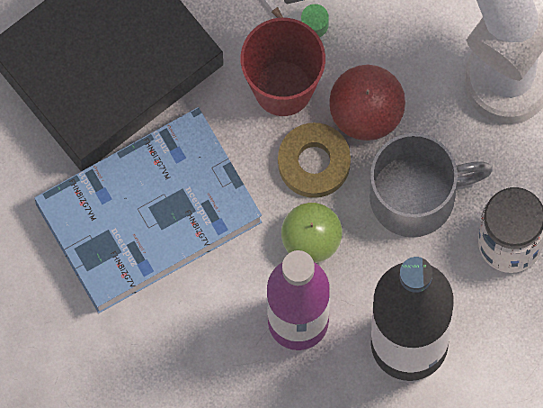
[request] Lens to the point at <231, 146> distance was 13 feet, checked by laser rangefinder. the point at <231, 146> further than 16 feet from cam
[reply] No.
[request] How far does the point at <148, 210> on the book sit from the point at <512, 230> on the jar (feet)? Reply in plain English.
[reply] I get 1 foot.
